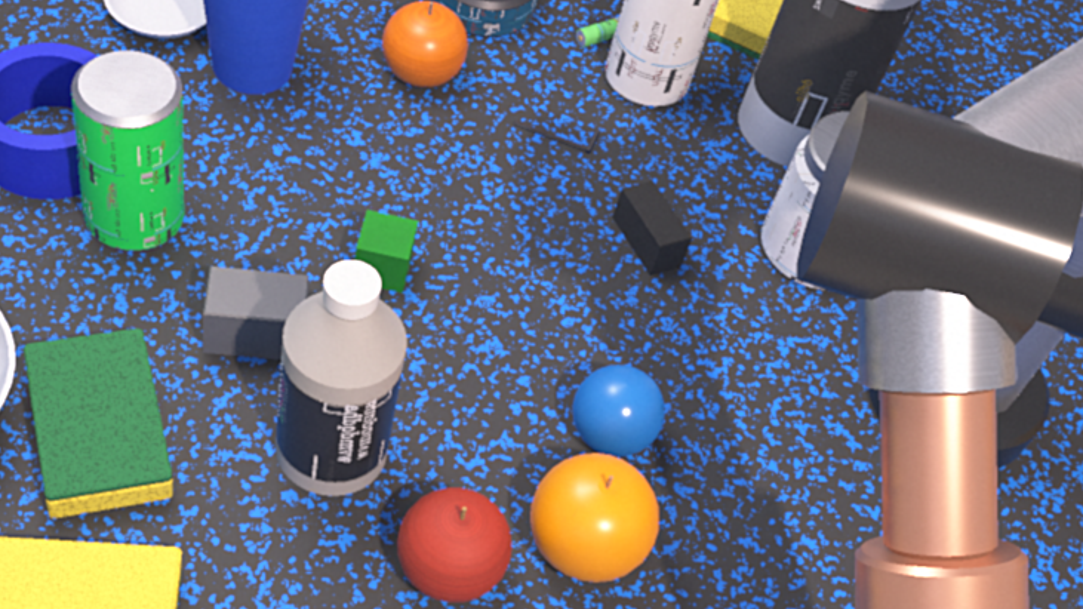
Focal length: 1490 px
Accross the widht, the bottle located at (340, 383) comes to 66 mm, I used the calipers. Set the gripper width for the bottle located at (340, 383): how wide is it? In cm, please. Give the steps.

Physical size ≈ 6.6 cm (as stated)
So the width is 6.6 cm.
